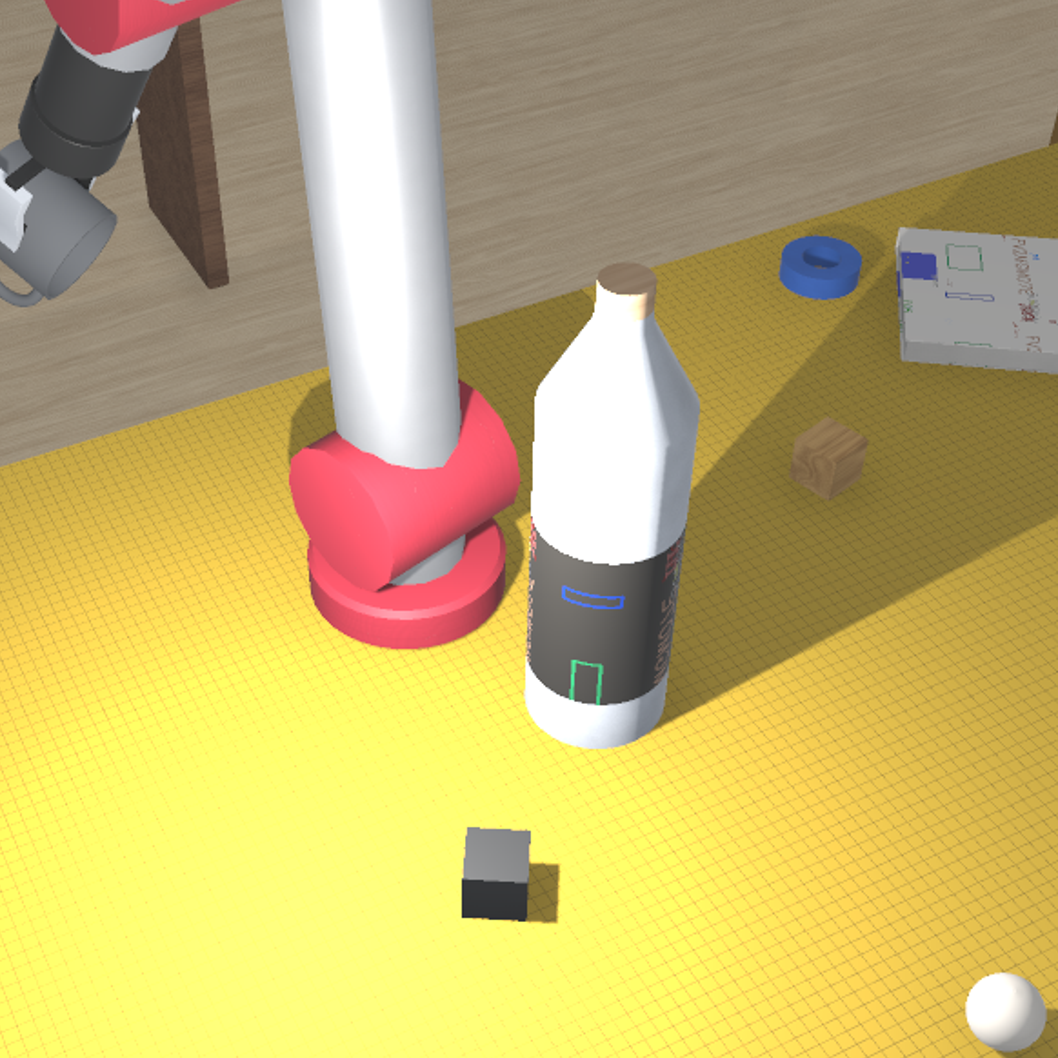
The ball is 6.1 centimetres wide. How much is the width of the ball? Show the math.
Actual size = 6.1 cm (your figure)
No estimate is needed, so the answer is 6.1 cm.
